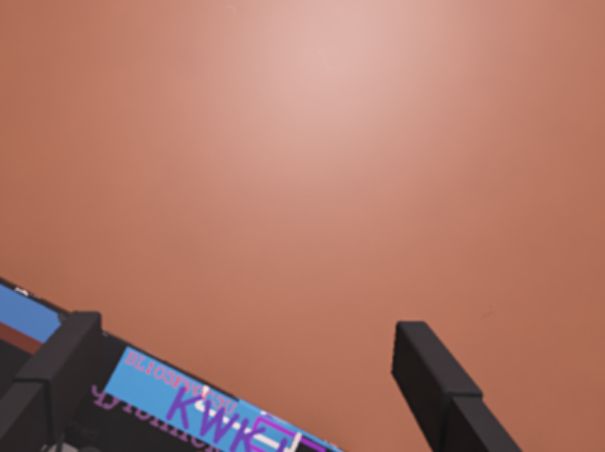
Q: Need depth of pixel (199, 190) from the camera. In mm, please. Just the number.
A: 223
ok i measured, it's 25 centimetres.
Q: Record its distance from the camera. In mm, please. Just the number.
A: 250
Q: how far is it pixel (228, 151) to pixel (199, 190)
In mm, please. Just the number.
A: 23
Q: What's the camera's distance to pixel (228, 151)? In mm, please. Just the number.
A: 257
